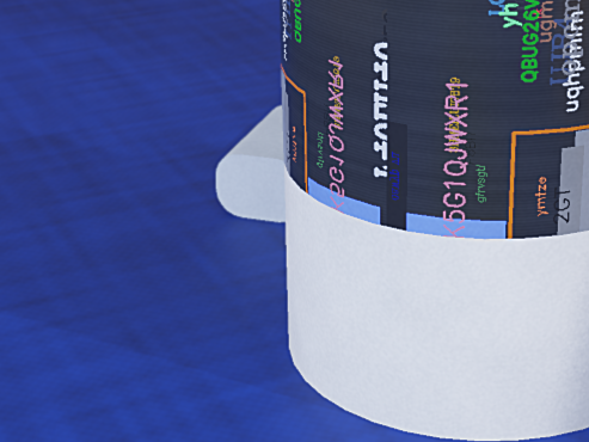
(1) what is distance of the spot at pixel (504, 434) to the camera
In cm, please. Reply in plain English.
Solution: The distance between the lens and the spot at pixel (504, 434) is 27.9 centimetres.
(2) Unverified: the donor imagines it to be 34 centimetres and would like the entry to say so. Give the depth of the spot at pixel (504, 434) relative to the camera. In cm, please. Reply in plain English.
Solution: The spot at pixel (504, 434) is at a depth of 27.9 centimetres.
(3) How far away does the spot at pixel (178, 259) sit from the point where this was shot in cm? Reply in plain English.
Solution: Relative to the camera, the spot at pixel (178, 259) sits at a depth of 34.9 centimetres.
